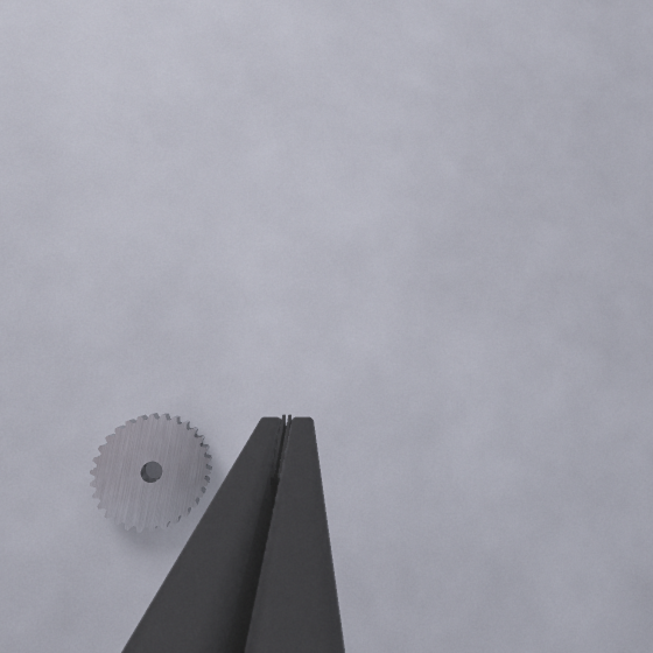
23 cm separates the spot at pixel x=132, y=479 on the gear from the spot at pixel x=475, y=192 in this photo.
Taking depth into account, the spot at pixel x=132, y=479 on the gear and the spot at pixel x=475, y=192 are 23 cm apart.
